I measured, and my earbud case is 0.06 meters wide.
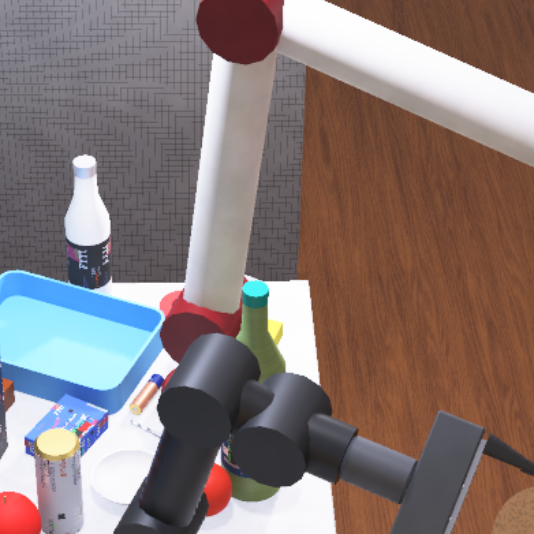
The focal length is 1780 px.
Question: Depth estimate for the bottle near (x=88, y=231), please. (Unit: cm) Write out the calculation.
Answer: Real span ≈ 5.6 cm
Edges: (66, 226), (108, 224)
Span in the image = √((108 - 66)² + (226 - 224)²) = 42 px
Depth = focal length × real span / span in the image = 1780 × 5.6 / 42 = 237.3 cm
